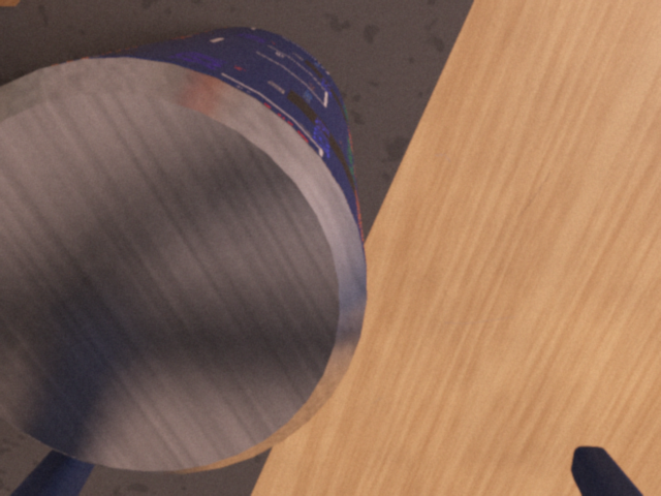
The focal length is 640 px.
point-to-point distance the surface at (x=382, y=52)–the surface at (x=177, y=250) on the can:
12.8cm
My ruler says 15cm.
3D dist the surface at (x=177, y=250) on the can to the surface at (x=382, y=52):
15cm
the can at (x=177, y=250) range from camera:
10.2cm
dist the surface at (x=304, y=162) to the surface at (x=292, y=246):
1.3cm
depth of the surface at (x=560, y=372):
27.5cm
